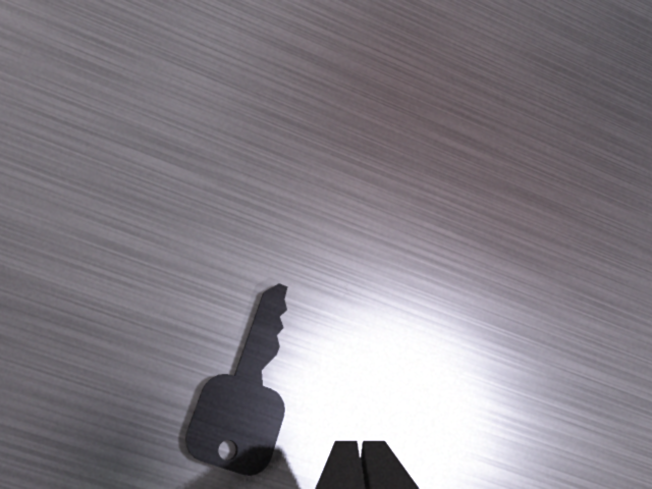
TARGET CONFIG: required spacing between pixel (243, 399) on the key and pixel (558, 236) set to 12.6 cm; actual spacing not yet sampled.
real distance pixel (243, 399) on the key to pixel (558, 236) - 9.5 cm
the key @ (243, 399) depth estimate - 13.5 cm
